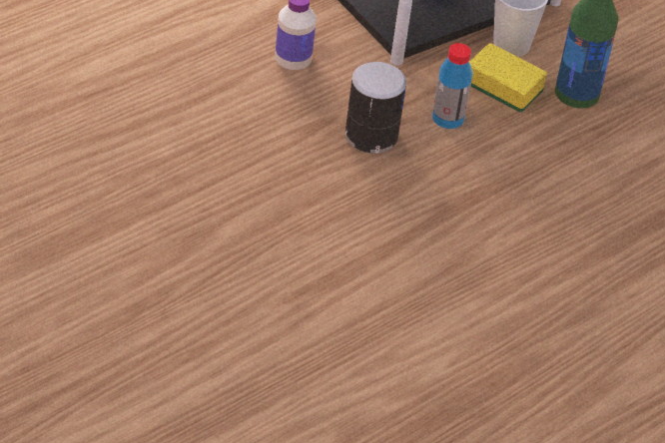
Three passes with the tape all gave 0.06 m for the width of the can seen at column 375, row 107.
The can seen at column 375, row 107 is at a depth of 2.05 m.
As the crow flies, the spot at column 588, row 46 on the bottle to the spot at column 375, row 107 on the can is 0.27 m.
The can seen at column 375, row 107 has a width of 0.06 m.
